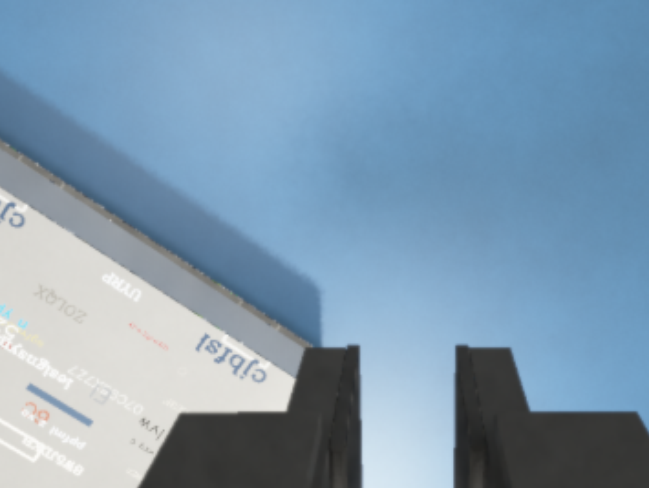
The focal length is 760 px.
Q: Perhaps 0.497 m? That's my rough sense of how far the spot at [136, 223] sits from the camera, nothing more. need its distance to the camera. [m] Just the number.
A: 0.247
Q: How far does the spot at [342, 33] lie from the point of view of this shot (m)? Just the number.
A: 0.225
